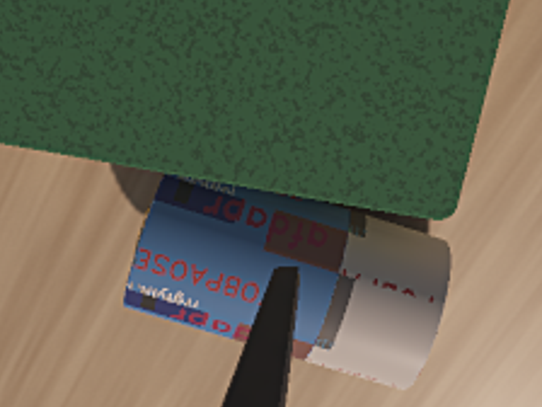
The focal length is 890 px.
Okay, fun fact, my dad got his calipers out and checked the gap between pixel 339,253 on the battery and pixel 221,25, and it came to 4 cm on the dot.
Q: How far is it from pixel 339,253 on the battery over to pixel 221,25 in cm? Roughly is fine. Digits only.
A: 4
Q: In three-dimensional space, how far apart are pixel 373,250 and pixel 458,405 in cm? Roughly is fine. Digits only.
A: 5
